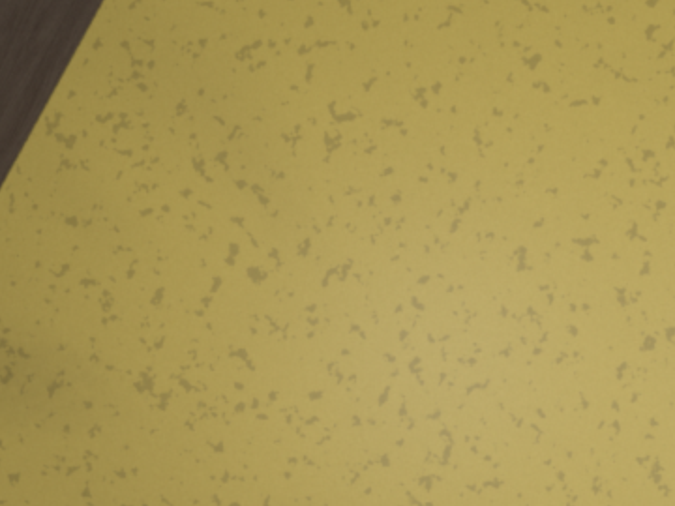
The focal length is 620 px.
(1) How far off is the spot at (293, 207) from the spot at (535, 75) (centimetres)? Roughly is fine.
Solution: 11 cm
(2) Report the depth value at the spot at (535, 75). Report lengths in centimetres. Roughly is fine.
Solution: 24 cm
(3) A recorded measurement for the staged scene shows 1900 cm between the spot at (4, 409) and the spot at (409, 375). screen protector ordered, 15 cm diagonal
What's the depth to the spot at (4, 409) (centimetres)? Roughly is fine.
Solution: 28 cm
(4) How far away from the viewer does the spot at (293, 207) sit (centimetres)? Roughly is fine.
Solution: 26 cm
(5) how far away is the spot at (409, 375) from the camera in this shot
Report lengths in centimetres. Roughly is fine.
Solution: 25 cm
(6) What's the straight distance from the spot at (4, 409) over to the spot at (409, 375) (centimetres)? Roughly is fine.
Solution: I think there's been a mix-up: it looks like 17 cm, not 1900 cm.
